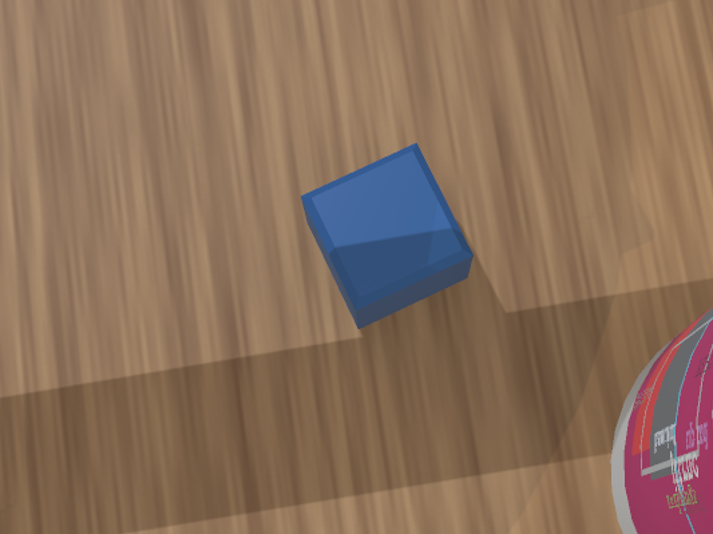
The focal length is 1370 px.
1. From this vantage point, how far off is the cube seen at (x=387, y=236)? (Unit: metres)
About 0.237 meters
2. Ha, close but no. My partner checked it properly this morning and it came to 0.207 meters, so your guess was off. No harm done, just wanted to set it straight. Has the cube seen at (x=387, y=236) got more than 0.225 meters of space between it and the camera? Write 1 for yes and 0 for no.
0
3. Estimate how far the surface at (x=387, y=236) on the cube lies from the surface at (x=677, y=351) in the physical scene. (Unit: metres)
About 0.047 meters
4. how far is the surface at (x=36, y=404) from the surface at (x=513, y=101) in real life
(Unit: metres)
About 0.094 meters
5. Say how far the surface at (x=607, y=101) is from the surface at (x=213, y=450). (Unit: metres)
About 0.088 meters
